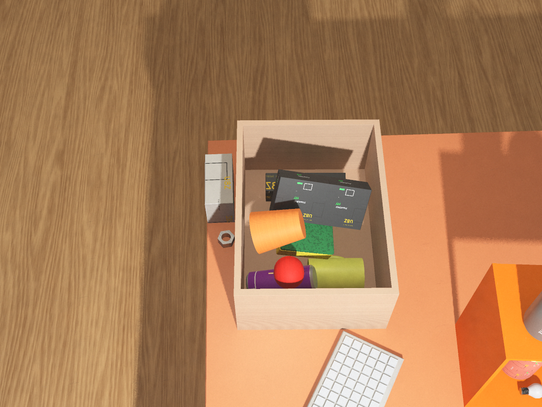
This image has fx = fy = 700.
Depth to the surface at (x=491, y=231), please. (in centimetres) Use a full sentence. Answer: The surface at (x=491, y=231) is at a depth of 152.7 cm.
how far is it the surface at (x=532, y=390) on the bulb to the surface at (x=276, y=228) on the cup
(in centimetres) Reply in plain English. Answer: Straight-line distance, the surface at (x=532, y=390) on the bulb to the surface at (x=276, y=228) on the cup: 57.1 cm.
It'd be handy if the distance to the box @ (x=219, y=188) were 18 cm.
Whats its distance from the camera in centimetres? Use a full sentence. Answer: Seen from the camera, the box @ (x=219, y=188) lies at a depth of 148.8 cm.
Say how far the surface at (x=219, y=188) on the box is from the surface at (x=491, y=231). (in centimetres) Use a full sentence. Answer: A straight line from the surface at (x=219, y=188) on the box to the surface at (x=491, y=231) would be 60 cm long.
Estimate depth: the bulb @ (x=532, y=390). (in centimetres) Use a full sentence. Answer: The z-distance from the camera to the bulb @ (x=532, y=390) is 131.3 cm.
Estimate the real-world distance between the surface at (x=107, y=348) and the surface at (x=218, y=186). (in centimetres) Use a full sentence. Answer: Between the surface at (x=107, y=348) and the surface at (x=218, y=186), the distance is 86.1 cm.
